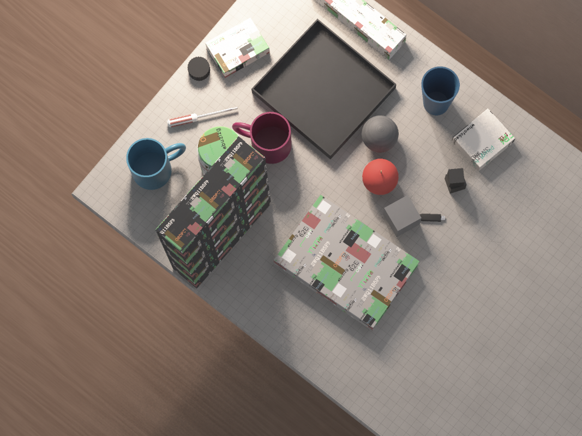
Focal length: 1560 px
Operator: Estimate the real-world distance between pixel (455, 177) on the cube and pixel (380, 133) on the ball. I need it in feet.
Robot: approximately 0.5 feet
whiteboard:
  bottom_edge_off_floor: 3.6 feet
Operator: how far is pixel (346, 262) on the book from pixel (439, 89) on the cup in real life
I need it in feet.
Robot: approximately 1.2 feet
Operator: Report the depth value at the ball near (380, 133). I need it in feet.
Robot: approximately 9.1 feet
